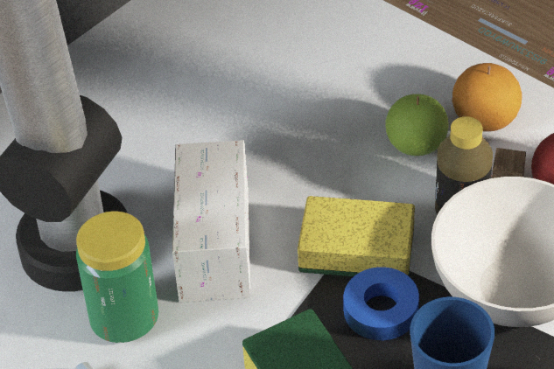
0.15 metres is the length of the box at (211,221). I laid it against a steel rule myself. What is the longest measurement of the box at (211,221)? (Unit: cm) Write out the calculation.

Real span ≈ 15.0 cm (given)
So the length is 15.0 cm.
